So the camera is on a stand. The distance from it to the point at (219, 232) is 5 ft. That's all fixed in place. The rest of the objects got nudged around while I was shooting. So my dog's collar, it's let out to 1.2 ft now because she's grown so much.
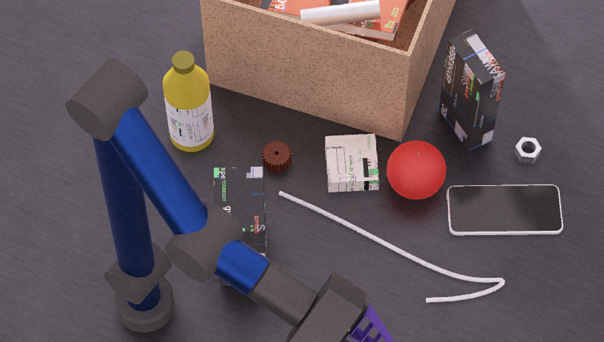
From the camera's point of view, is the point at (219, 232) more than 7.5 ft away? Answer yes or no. no
